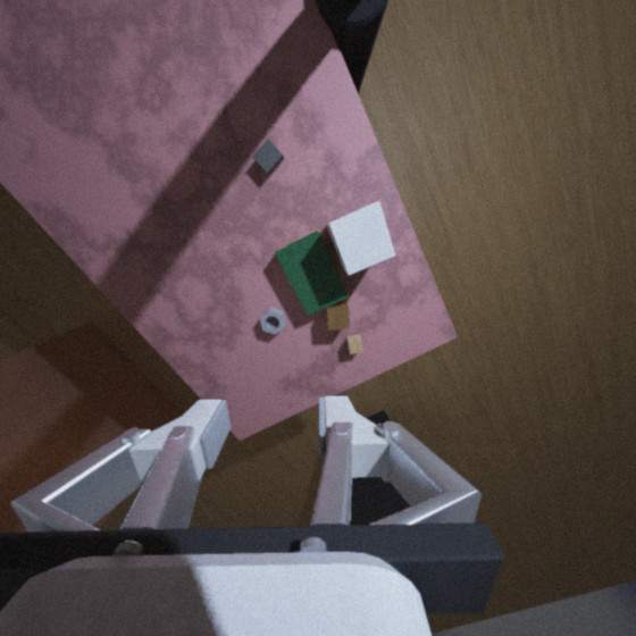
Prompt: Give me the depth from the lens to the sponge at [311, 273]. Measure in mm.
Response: 372

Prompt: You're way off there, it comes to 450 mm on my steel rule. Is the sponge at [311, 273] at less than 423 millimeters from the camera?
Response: No.

